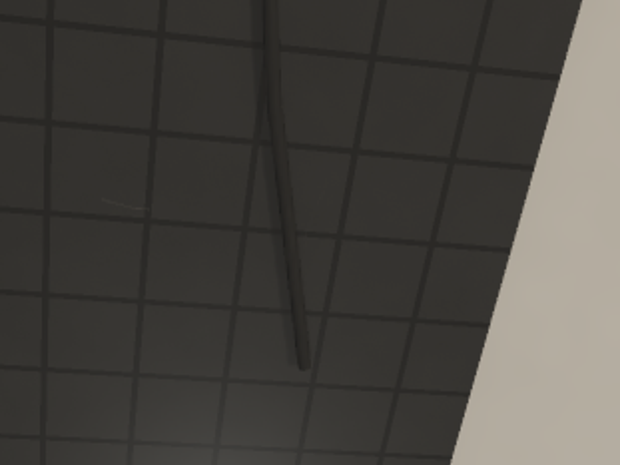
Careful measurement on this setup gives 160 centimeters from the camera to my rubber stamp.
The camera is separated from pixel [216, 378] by 42.2 centimeters.
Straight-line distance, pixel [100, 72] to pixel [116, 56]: 0.7 centimeters.
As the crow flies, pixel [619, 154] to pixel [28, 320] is 21.2 centimeters.
